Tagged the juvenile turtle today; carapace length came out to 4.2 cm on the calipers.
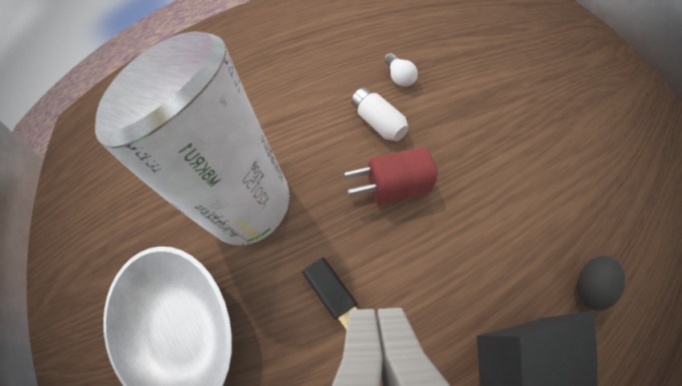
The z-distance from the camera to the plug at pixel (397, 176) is 16 cm.
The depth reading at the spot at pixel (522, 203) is 17.5 cm.
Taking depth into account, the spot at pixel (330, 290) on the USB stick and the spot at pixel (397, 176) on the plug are 7.8 cm apart.
